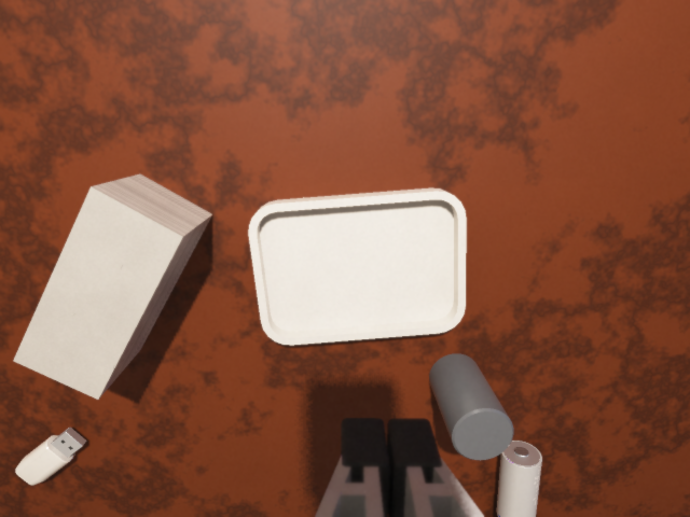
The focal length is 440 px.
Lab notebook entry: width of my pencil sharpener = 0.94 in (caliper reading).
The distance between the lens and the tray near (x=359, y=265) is 8 in.
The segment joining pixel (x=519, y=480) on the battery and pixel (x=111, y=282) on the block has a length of 9 in.
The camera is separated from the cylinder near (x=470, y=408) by 7 in.
